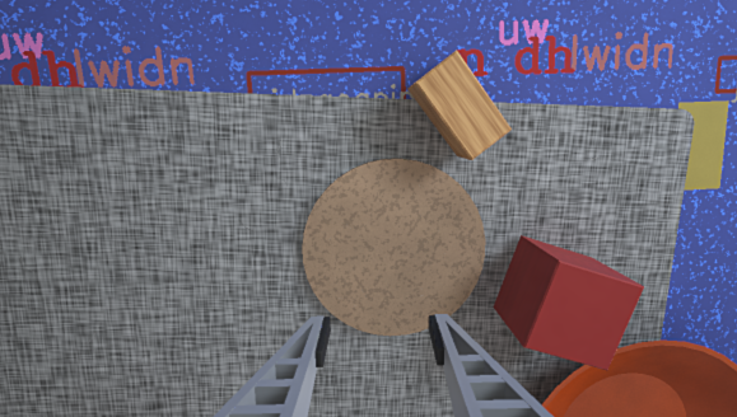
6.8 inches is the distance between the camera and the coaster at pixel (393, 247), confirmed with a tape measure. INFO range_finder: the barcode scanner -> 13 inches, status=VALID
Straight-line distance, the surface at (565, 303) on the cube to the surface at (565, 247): 1.6 inches.
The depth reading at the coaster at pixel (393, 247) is 6.8 inches.
